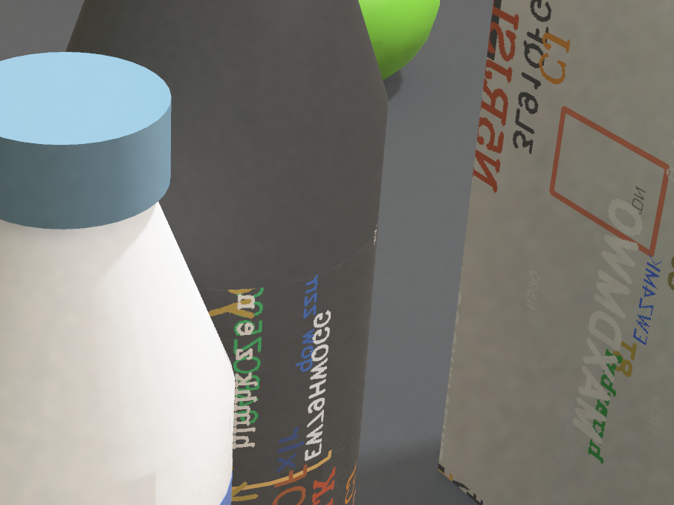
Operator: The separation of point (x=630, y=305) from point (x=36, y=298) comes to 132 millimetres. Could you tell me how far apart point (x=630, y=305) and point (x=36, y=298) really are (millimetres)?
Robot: 132 millimetres
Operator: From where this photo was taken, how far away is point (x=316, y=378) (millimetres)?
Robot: ~247 millimetres
